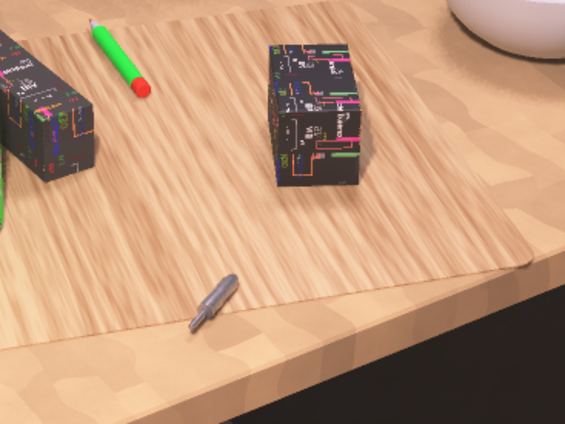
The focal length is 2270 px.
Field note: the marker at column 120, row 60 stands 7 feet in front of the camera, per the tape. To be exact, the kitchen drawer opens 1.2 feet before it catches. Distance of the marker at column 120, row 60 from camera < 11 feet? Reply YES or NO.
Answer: YES.
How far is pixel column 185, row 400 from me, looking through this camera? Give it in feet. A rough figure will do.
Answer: Depth: 6 feet.
